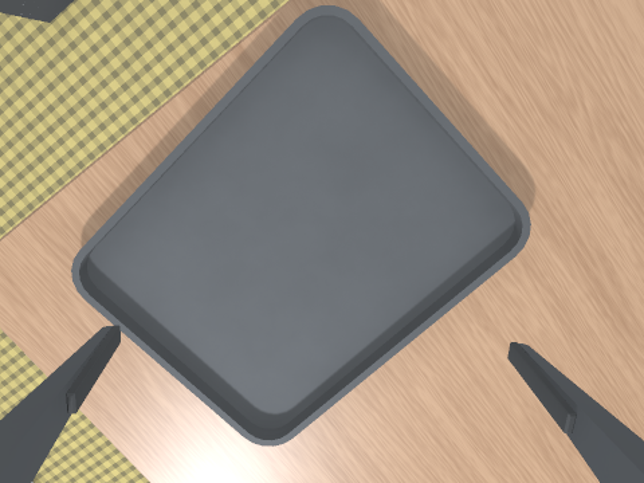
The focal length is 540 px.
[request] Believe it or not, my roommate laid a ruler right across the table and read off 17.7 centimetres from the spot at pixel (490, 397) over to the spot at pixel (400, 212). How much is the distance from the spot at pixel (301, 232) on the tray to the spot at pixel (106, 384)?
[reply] 21.1 centimetres
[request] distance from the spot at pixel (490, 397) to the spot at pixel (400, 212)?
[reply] I get 17.7 centimetres.
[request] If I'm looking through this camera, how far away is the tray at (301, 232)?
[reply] Depth: 40.4 centimetres.
